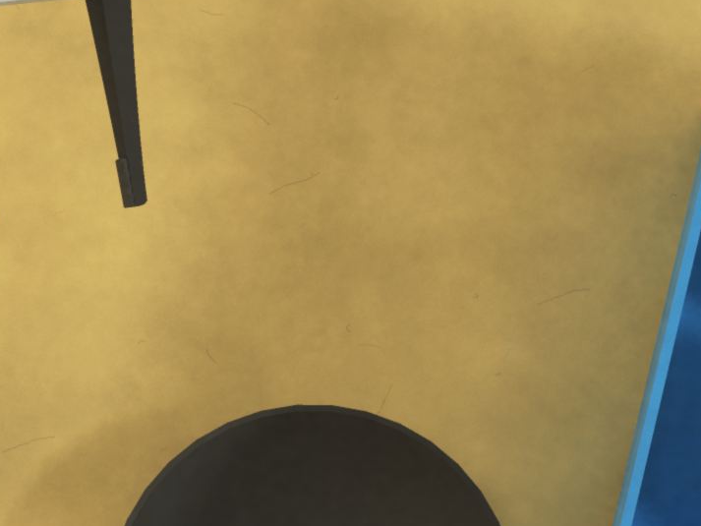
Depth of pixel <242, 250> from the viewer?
2.36m.

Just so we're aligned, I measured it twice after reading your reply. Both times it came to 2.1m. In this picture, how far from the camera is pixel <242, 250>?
2.1m.

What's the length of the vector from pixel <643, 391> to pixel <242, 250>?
0.18m.

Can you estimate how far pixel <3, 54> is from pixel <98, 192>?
0.07m.

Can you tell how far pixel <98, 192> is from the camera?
2.11m.

